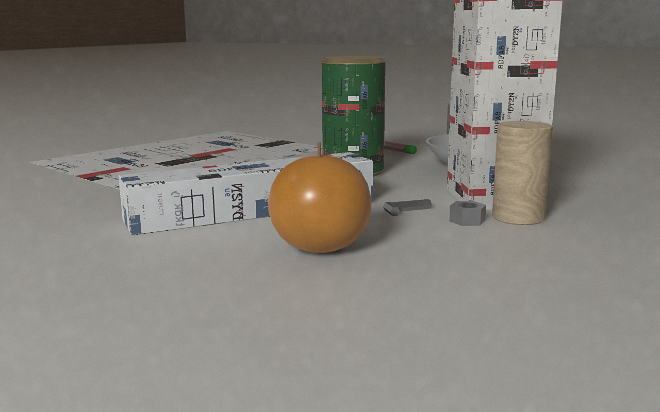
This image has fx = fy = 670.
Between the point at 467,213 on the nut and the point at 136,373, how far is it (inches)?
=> 12 inches
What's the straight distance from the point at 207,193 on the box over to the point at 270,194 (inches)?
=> 3.6 inches
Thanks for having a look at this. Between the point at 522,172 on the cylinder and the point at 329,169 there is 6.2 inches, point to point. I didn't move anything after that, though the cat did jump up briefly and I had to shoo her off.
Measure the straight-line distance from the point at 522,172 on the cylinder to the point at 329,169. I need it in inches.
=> 6.2 inches
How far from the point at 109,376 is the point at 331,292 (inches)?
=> 5.3 inches
